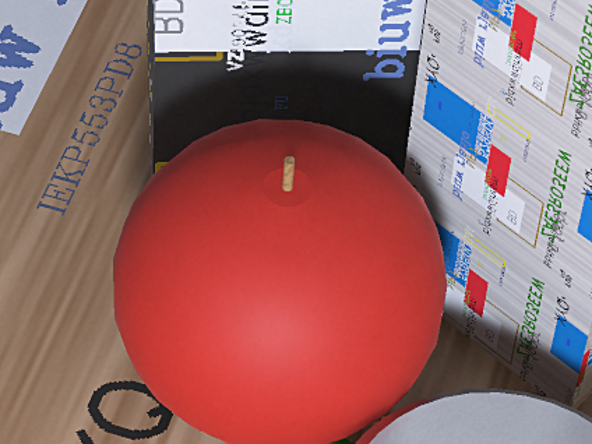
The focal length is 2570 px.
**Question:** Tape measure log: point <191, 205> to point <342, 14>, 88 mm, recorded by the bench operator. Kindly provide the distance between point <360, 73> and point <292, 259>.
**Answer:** 102 mm

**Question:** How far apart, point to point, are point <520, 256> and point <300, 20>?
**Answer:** 101 mm

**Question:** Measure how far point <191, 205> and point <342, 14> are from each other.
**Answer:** 88 mm

